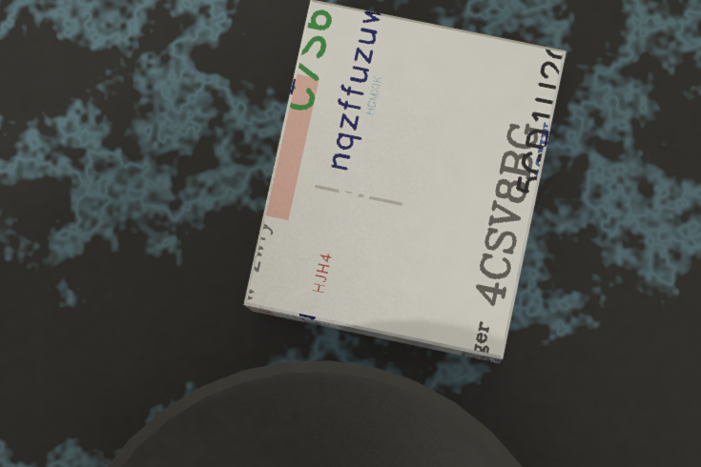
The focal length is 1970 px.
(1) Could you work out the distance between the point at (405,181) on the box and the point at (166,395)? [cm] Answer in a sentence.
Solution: The distance from the point at (405,181) on the box to the point at (166,395) is 9.5 cm.
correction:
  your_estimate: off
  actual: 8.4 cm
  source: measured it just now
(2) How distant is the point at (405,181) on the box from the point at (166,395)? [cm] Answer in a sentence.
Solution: From the point at (405,181) on the box to the point at (166,395) it is 8.4 cm.
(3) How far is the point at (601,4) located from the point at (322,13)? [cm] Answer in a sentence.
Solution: The segment joining the point at (601,4) and the point at (322,13) has a length of 7.5 cm.
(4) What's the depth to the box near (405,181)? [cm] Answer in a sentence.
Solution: Measured from the camera, the box near (405,181) is 48.2 cm away.
